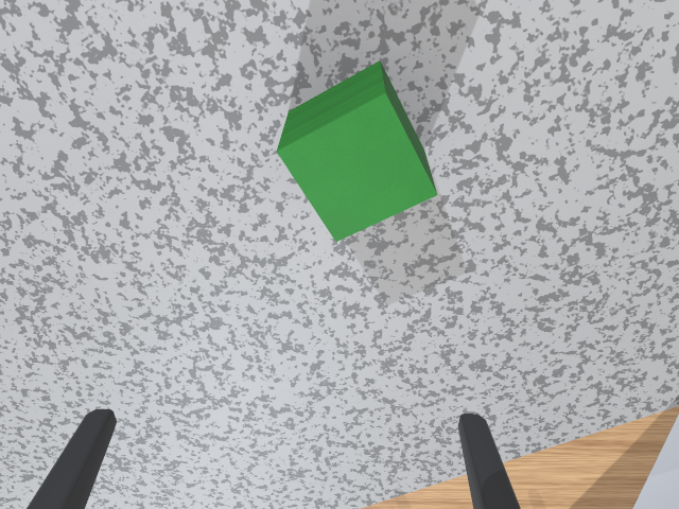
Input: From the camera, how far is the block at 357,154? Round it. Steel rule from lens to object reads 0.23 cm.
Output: 0.23 cm can't be right. It looks like about 18 cm.
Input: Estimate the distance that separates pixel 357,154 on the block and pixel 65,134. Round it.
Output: 13 cm
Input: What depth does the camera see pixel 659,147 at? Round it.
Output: 23 cm
